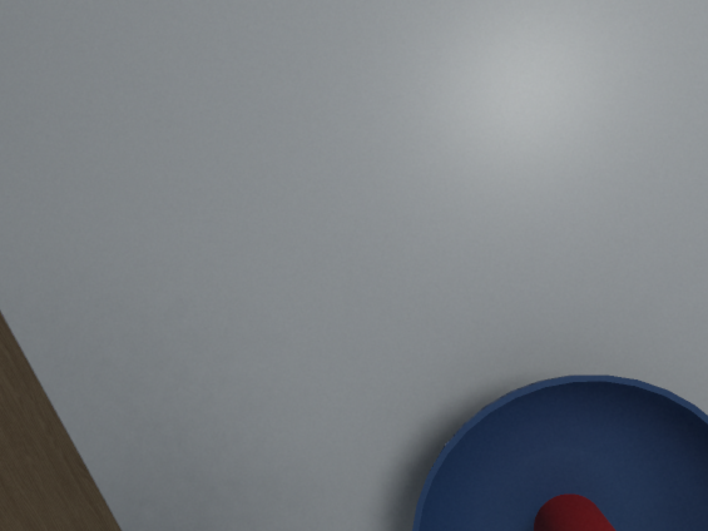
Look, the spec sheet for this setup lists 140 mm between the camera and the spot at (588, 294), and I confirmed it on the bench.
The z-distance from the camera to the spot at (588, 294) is 140 mm.
